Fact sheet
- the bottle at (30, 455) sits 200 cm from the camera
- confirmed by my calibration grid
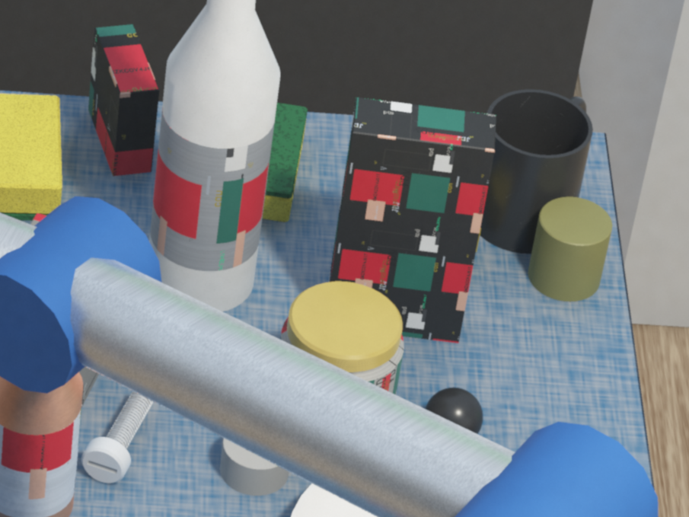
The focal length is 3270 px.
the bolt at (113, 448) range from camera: 207 cm
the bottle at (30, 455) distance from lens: 200 cm
